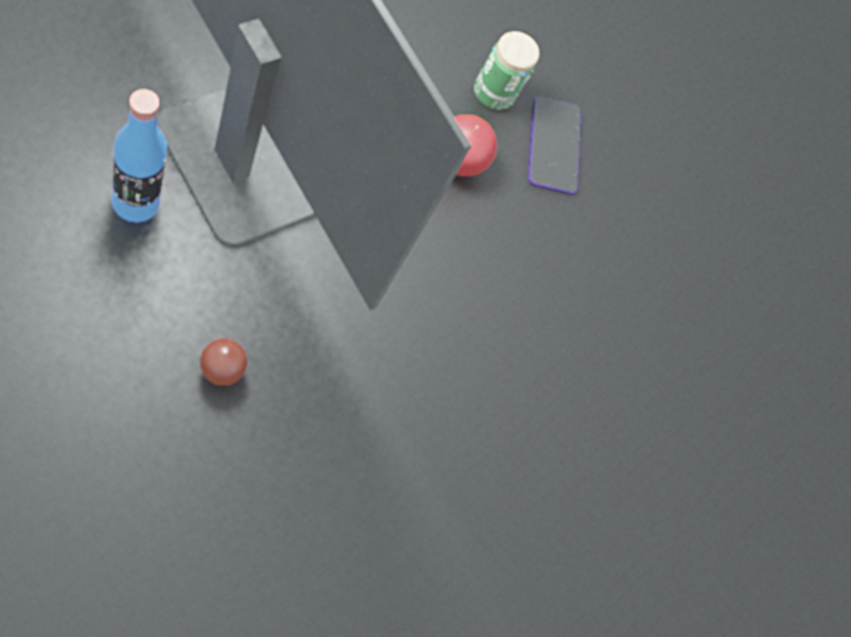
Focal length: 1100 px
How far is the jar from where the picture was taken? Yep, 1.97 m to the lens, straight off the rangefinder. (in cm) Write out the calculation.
Depth = 197.0 cm (your figure)
No estimate is needed, so the answer is 197.0 cm.
